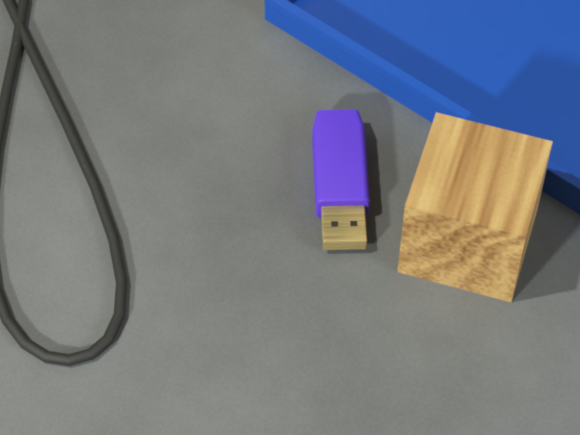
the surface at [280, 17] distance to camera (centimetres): 51.6
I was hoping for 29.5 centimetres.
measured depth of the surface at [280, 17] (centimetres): 51.6
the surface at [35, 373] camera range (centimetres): 45.3
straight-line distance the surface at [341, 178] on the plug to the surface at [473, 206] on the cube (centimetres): 4.8
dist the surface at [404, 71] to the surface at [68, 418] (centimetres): 14.7
